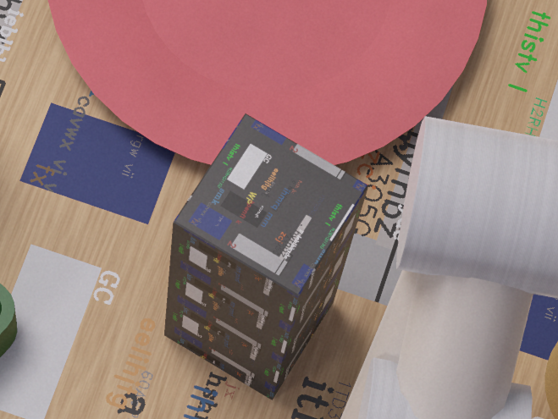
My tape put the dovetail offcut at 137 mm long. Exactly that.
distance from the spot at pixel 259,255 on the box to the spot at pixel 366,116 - 248 mm.
